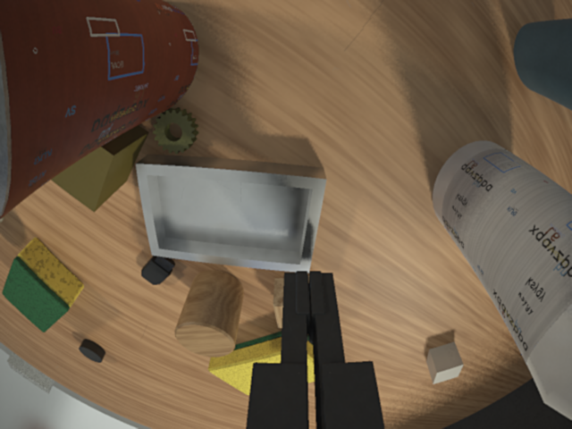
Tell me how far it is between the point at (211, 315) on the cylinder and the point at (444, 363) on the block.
~24.4 cm

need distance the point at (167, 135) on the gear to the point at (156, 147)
~1.5 cm

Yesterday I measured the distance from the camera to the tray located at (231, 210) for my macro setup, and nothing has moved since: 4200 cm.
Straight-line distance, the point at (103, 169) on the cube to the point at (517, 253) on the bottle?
~18.9 cm

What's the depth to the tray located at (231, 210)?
Roughly 17.3 cm. The 4200 cm figure must have the wrong number or unit.

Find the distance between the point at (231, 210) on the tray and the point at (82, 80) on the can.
~12.8 cm

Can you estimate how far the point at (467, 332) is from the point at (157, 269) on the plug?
~30.9 cm

